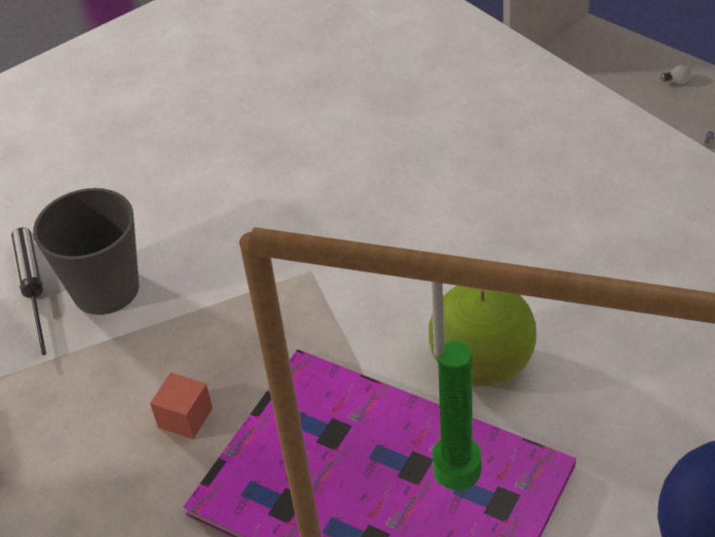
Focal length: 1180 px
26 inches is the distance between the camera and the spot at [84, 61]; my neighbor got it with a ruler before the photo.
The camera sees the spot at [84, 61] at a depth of 26 inches.
